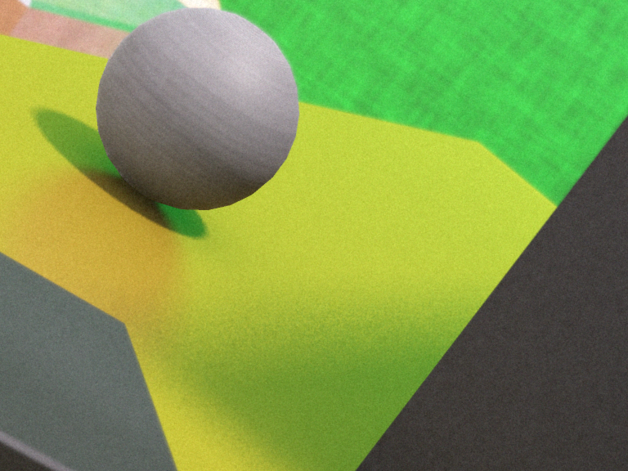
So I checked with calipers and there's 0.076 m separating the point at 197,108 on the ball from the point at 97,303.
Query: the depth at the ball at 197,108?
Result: 0.551 m
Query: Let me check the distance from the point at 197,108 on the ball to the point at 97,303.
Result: 0.076 m
